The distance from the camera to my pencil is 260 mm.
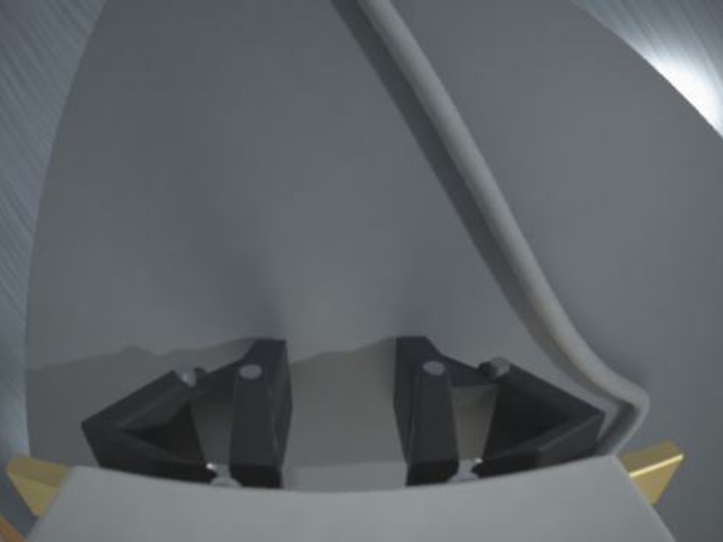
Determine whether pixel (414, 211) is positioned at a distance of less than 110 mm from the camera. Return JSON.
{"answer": true}
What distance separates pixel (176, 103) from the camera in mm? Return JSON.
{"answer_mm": 86}
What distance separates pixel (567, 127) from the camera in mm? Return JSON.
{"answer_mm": 86}
